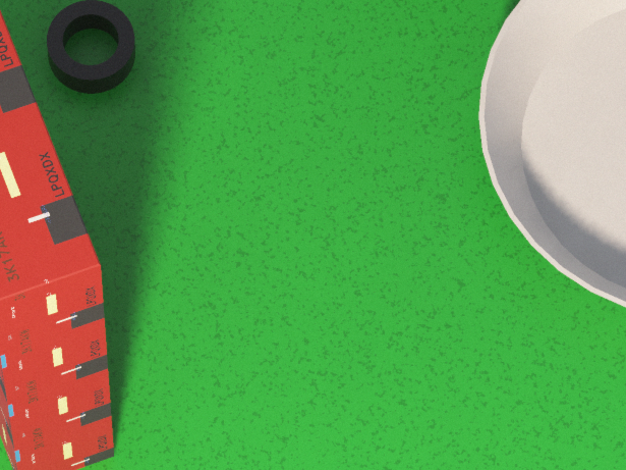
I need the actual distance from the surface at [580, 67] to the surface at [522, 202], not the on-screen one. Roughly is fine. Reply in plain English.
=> The Euclidean distance from the surface at [580, 67] to the surface at [522, 202] measures 0.1 m.
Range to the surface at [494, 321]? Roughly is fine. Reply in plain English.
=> Measured from the camera, the surface at [494, 321] is 2 m away.
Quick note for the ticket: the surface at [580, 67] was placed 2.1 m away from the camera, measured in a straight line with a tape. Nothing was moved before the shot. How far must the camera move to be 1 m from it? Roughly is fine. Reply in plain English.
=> Going by the figure you gave, it's 1.1 m.
